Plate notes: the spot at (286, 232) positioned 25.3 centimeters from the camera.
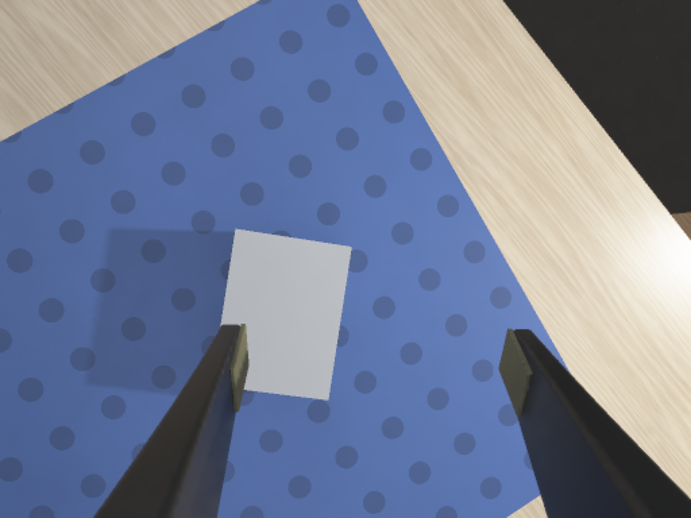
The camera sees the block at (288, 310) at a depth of 22 centimeters.
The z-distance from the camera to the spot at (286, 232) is 25.3 centimeters.
